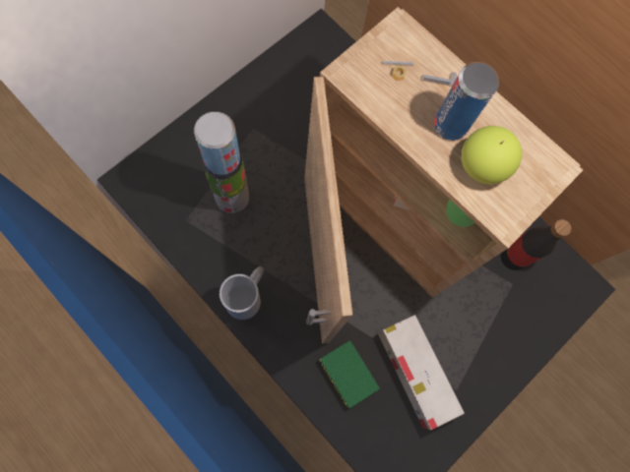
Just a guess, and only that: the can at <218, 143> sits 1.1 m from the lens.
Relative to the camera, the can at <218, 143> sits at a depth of 0.93 m.
